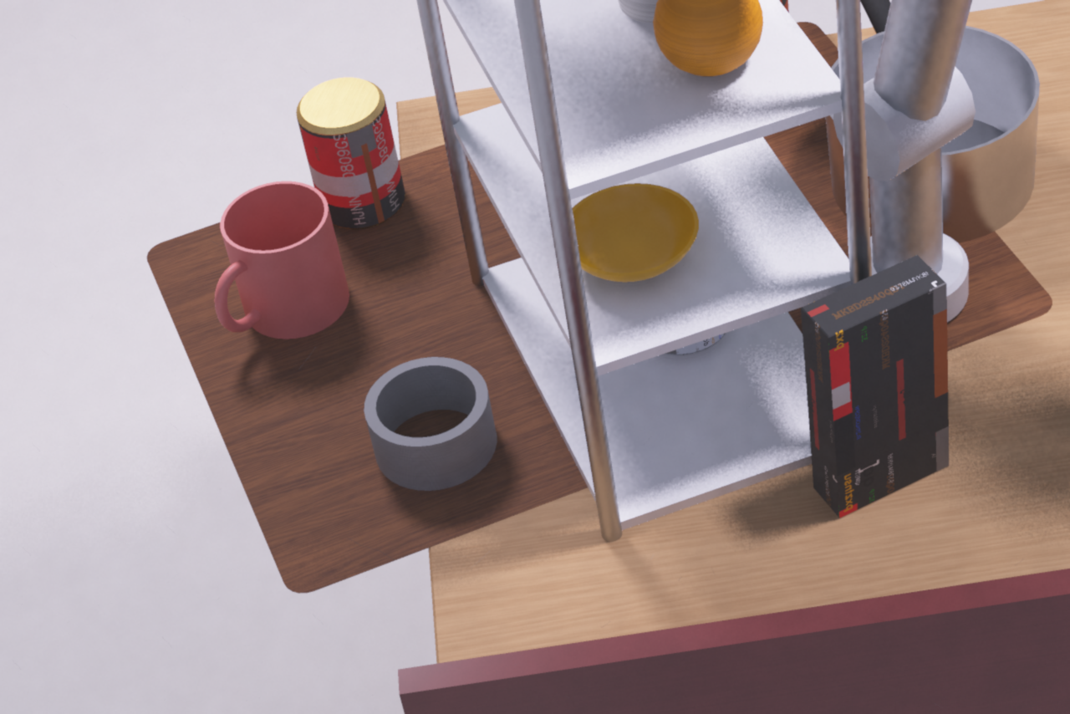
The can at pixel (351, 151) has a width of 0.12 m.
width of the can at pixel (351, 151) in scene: 0.12 m
